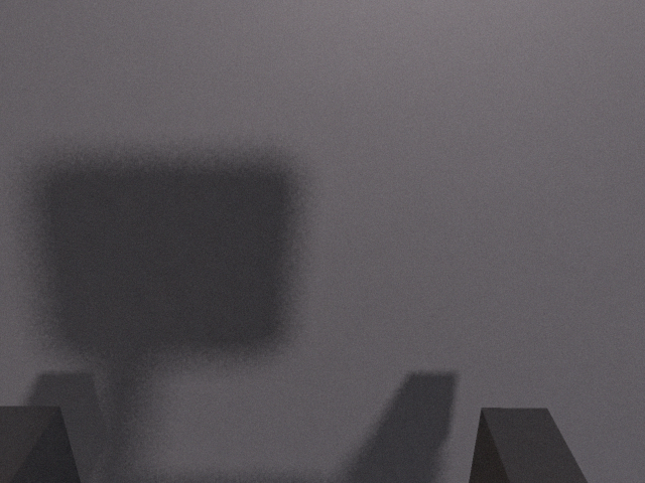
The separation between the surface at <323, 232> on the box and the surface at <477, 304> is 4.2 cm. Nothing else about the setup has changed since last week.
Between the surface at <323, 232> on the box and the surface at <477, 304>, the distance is 4.2 cm.
